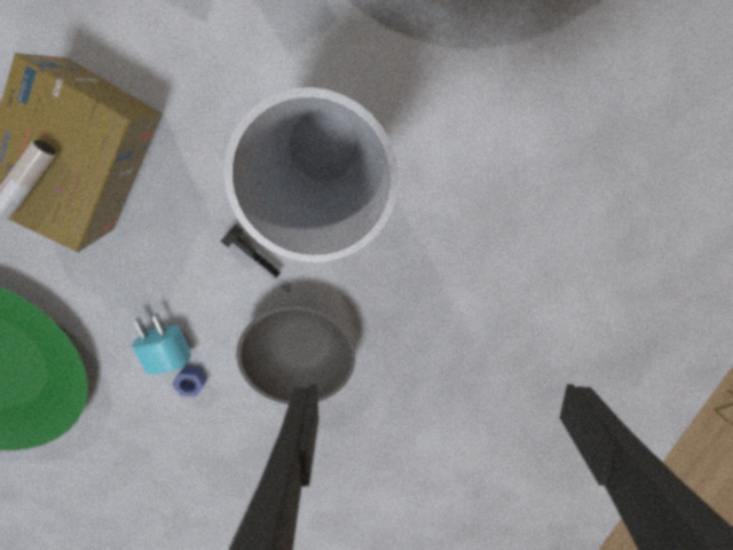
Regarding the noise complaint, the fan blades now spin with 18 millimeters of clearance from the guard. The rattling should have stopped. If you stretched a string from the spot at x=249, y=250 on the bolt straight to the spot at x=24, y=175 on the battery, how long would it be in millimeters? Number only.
114

